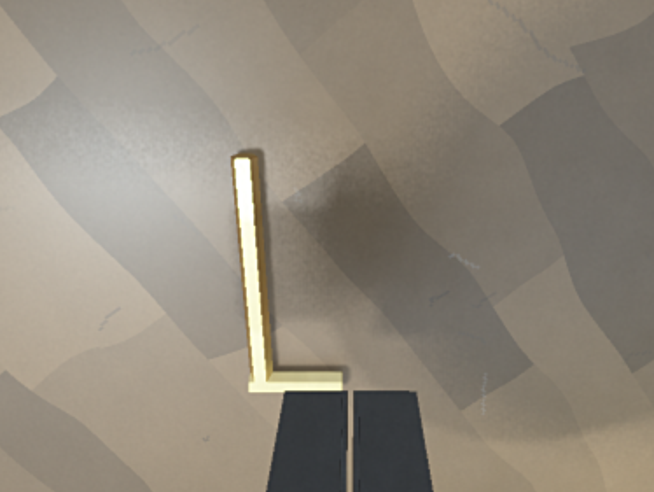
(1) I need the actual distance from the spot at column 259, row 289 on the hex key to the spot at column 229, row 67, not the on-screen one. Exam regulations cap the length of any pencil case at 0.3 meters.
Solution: 0.04 meters
